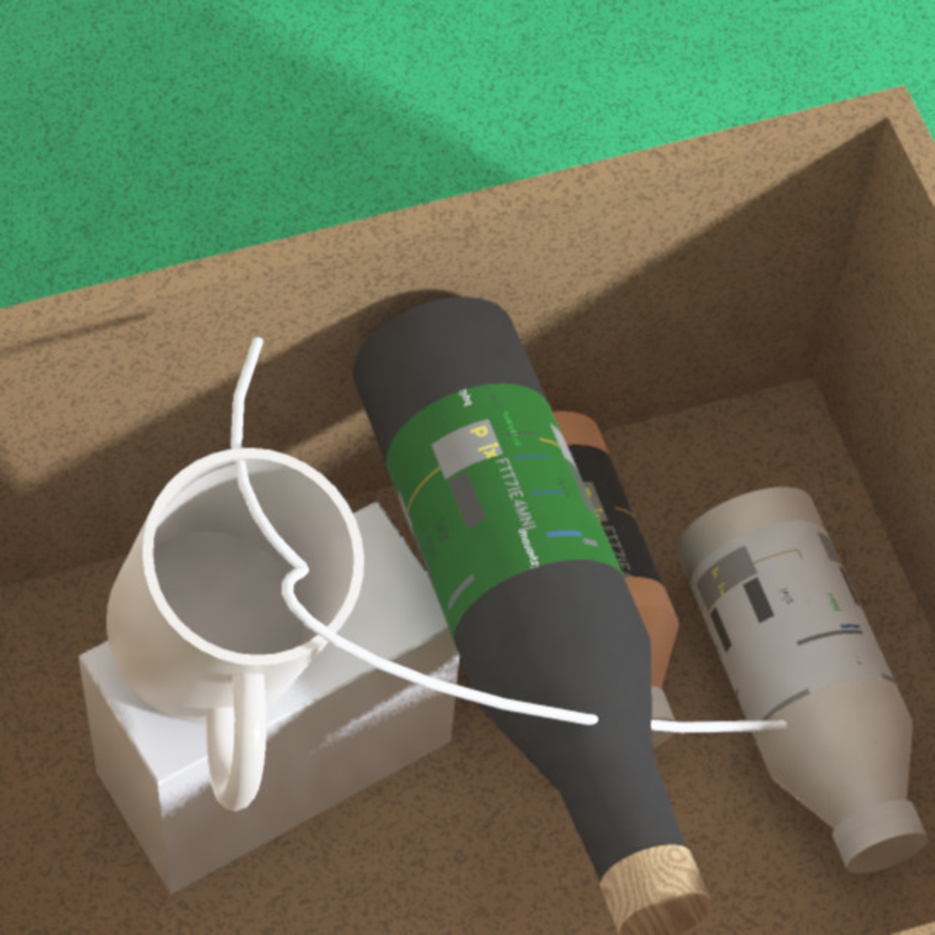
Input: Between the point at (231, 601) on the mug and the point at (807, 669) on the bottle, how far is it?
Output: 210 mm
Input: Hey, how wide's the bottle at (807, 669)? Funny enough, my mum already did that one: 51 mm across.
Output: 51 mm
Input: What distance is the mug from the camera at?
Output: 905 mm
